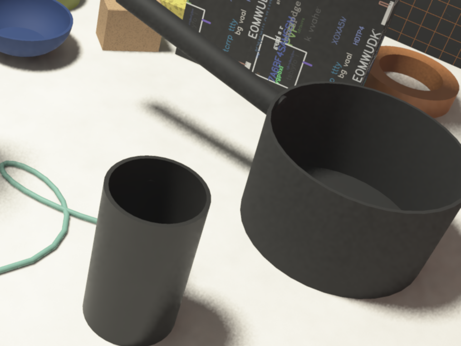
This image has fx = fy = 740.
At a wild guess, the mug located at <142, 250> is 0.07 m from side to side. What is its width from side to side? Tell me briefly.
The true width of the mug located at <142, 250> is 0.065 m.
